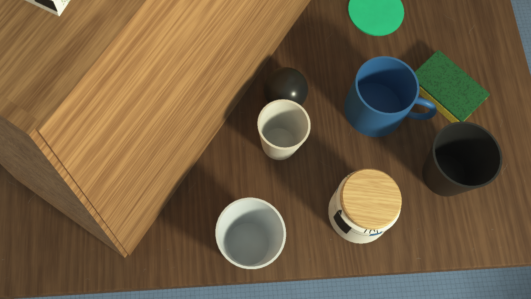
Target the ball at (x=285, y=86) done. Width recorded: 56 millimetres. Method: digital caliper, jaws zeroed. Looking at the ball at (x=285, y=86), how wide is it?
56 millimetres
